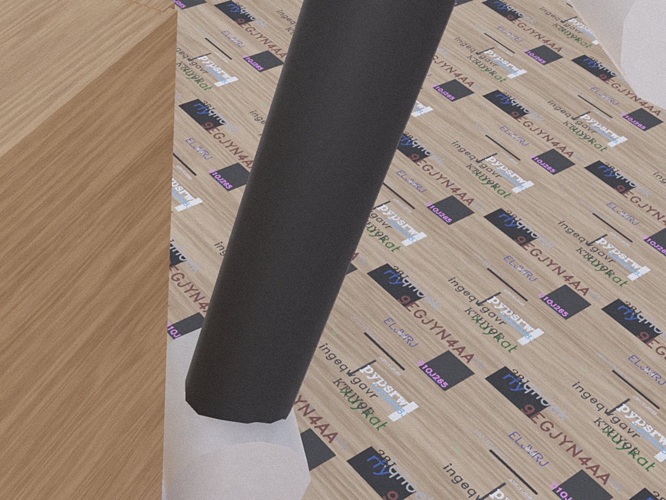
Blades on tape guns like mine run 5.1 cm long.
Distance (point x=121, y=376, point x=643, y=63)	24.8 cm
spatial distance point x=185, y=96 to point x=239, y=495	64.7 cm
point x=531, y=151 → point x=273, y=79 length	30.3 cm
